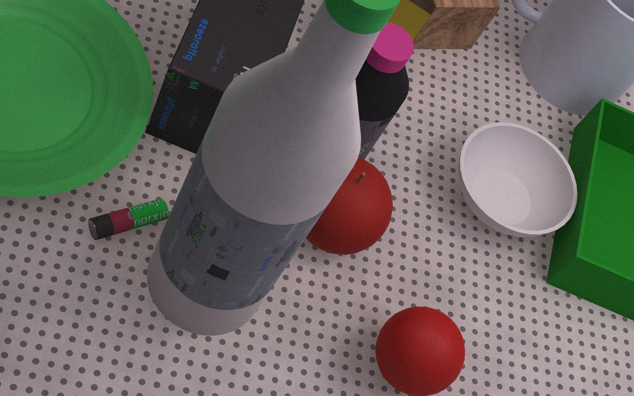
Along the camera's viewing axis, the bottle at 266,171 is 55.8cm out.
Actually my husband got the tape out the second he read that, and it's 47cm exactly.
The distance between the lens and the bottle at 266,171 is 47cm.
